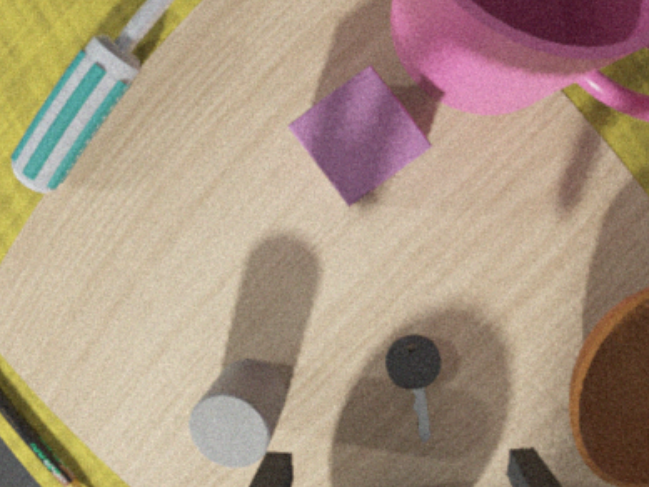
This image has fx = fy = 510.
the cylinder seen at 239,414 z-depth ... 6.9 in.
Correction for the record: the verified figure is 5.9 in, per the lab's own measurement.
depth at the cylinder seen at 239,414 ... 5.9 in.
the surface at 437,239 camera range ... 6.8 in.
